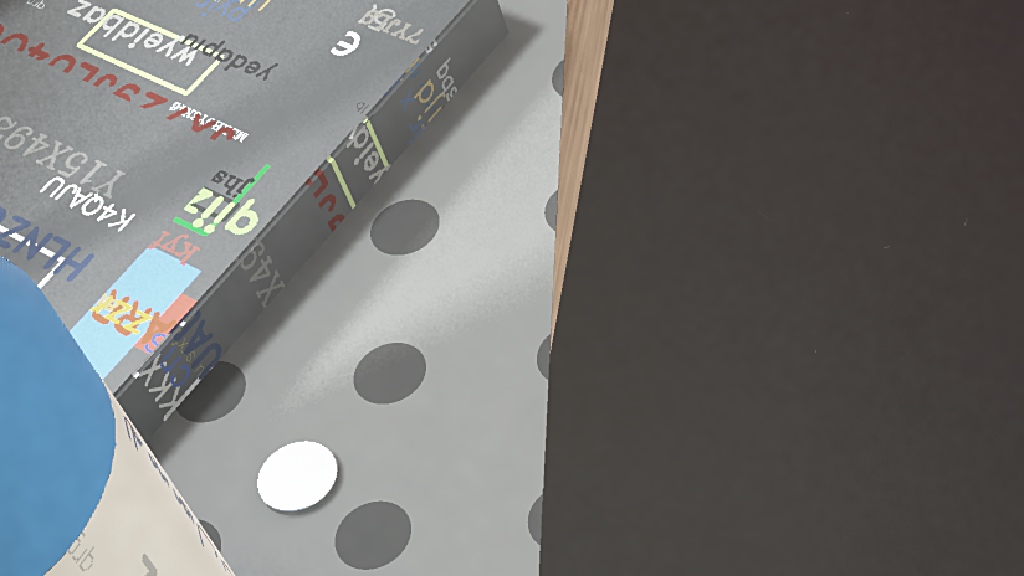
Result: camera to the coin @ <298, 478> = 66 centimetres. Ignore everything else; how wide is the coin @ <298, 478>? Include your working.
Distance from the camera = 66.0 cm (from the question)
Opposite edges: (261, 496), (335, 459)
Size in the image = sqrt((335 - 261)^2 + (496 - 459)^2) = 83 px
Focal length ≈ 2200 px
Real size = distance from the camera * size in the image / focal length = 66.0 * 83 / 2200 = 2.5 cm
